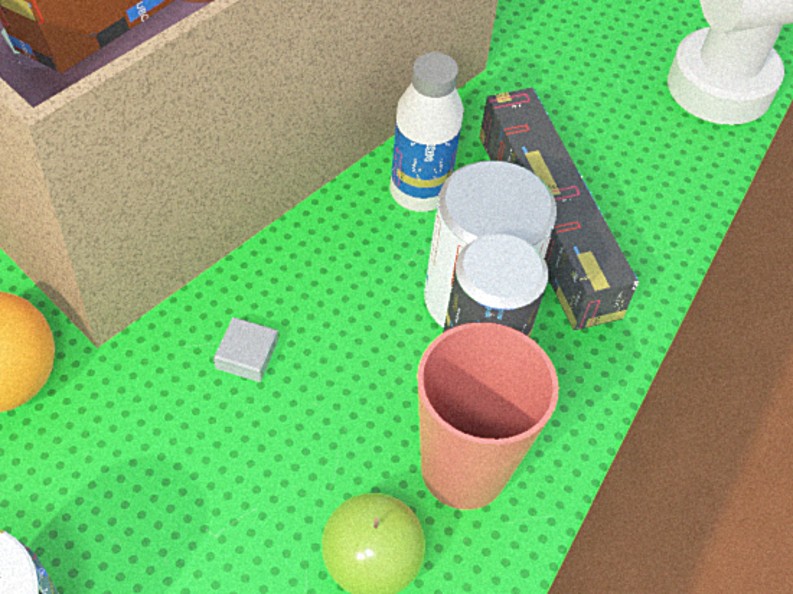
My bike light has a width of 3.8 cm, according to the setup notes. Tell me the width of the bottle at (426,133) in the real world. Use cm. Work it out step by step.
Distance from the camera ≈ 75.3 cm
Edge pixels: (396, 127), (459, 136)
Apparent span = √((459 − 396)² + (136 − 127)²) = 64 px
Focal length ≈ 1080 px
Actual span = distance from the camera × apparent span ÷ focal length = 75.3 × 64 ÷ 1080 = 4.5 cm
